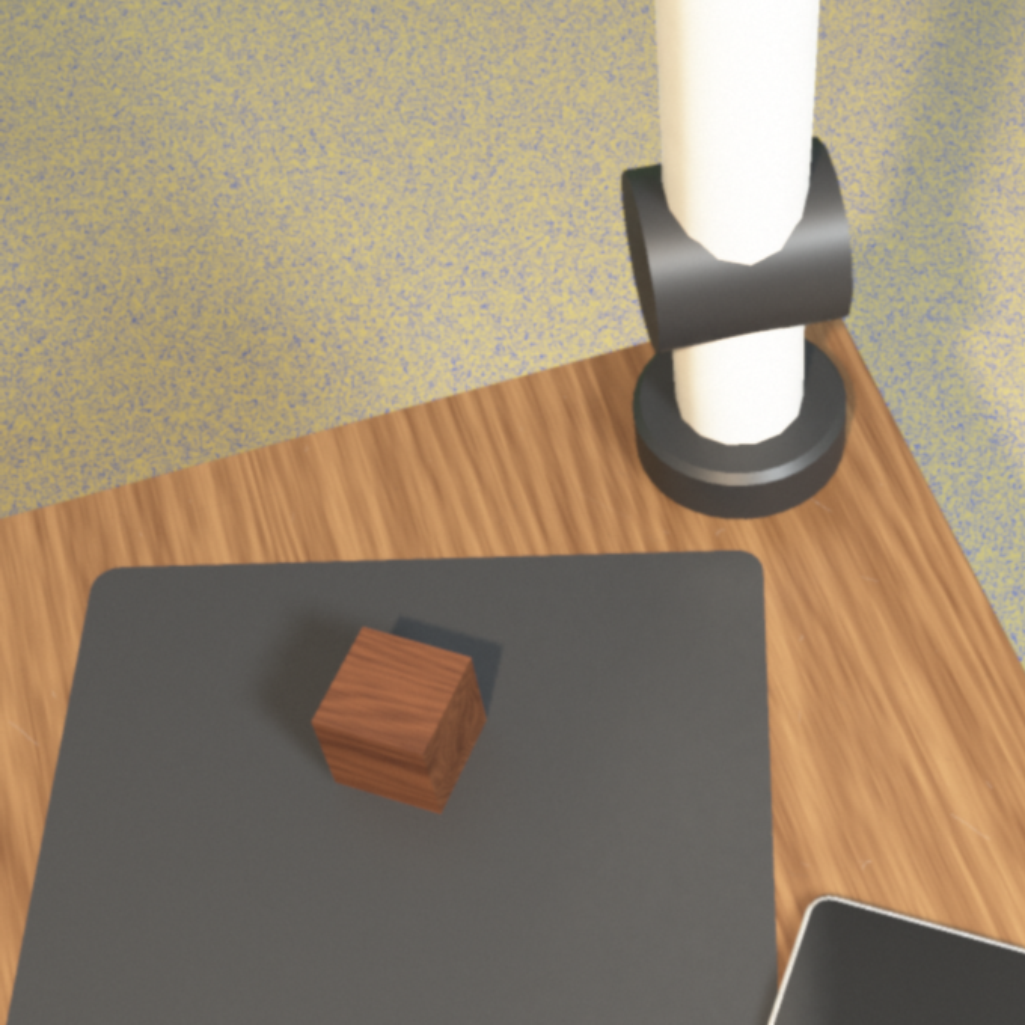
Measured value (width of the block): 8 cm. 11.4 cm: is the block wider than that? No.
